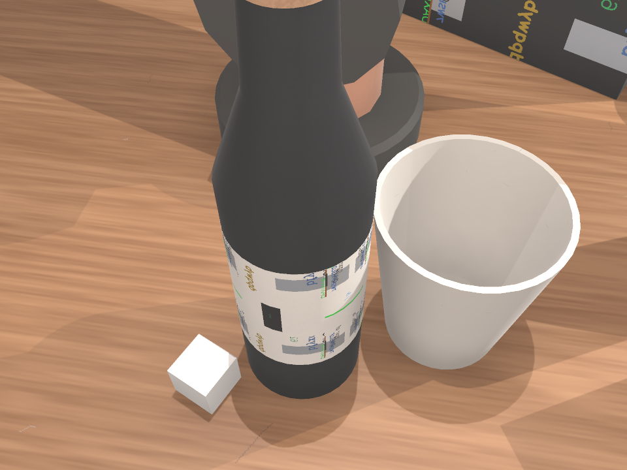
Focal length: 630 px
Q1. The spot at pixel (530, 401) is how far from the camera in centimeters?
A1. 32

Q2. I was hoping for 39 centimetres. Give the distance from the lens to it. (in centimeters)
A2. 32

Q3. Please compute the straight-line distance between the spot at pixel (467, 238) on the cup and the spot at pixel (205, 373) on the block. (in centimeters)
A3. 15.3

